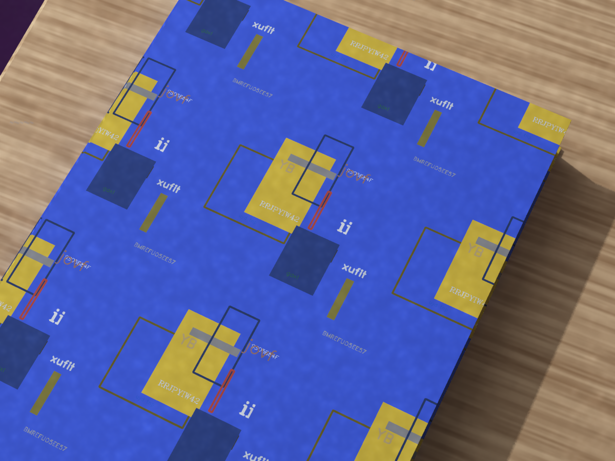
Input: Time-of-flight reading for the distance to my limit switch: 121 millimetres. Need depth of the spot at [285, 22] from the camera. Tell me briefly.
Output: It's roughly 394 millimetres from the lens.
